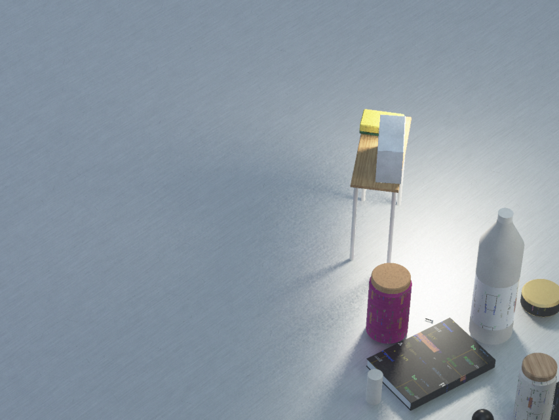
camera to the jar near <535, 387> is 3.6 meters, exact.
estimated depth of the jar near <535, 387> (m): 3.6
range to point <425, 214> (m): 4.14
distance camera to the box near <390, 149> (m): 3.82
